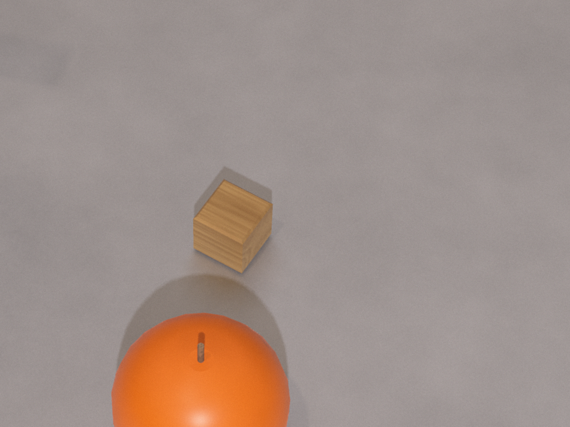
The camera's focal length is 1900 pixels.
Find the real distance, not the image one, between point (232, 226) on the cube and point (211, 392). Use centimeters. 10.6
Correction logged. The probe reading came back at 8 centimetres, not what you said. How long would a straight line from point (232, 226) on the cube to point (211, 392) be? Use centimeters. 8
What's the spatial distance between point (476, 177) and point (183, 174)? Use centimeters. 9.6
